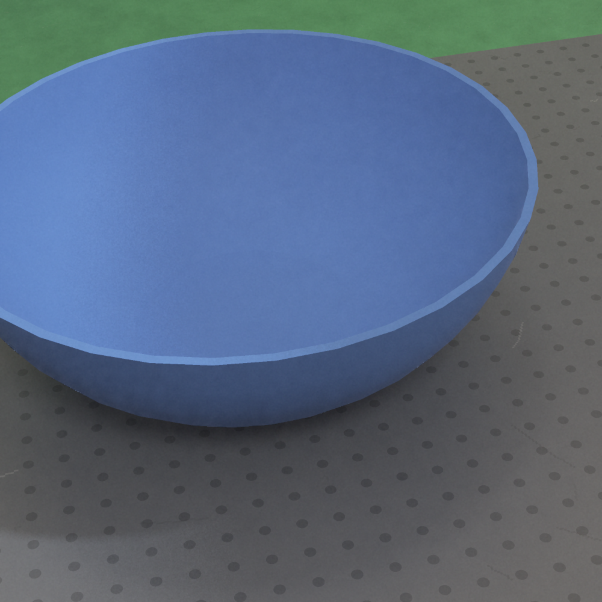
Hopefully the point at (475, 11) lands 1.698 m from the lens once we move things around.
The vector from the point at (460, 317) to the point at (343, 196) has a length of 0.13 m.
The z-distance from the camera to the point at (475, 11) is 2.139 m.
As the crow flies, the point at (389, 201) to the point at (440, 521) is 0.141 m.
